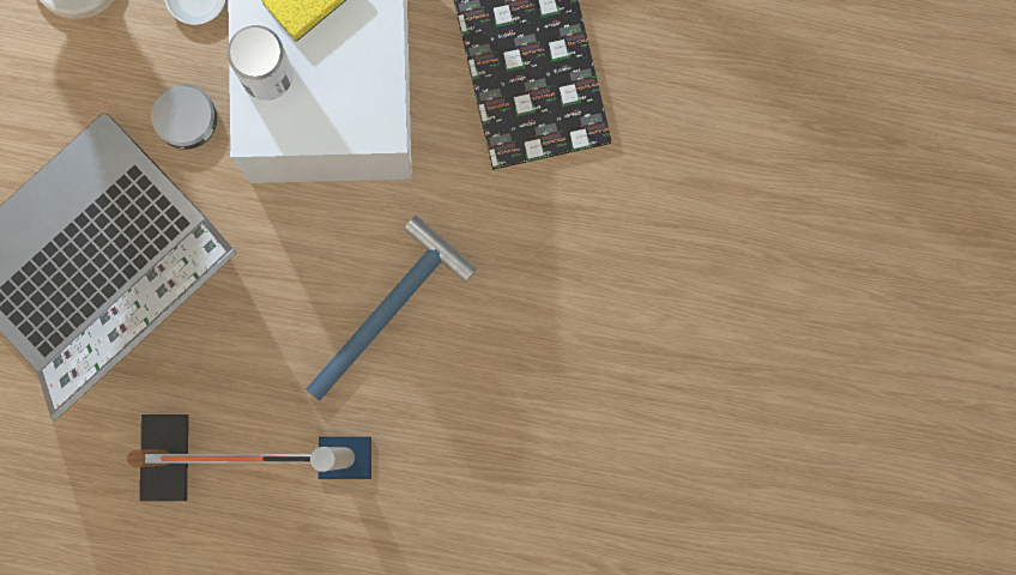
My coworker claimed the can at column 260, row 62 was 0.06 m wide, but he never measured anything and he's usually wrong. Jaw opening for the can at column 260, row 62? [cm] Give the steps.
Depth ~ 195.6 cm
Endpoints: (236, 74), (284, 50)
Span in the image = sqrt((284 - 236)**2 + (74 - 50)**2) = 54 px
Focal length ~ 1670 px
True span = depth * span in the image / focal length = 195.6 * 54 / 1670 = 6.3 cm
